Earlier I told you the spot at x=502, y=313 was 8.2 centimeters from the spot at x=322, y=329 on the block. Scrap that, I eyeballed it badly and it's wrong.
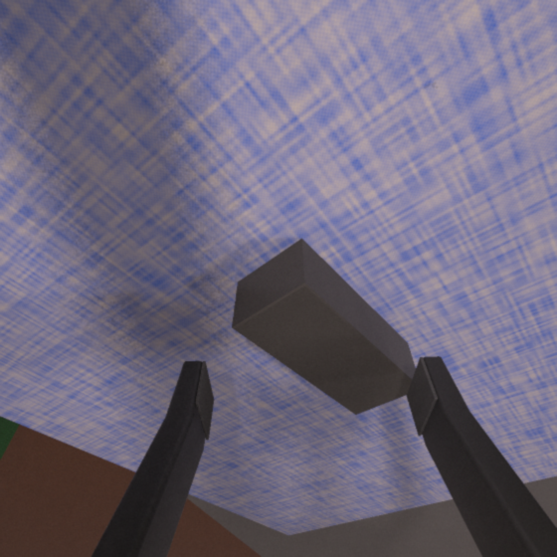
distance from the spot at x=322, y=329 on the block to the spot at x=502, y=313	8.6 centimeters
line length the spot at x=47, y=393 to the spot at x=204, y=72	18.9 centimeters
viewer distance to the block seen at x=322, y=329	13.4 centimeters
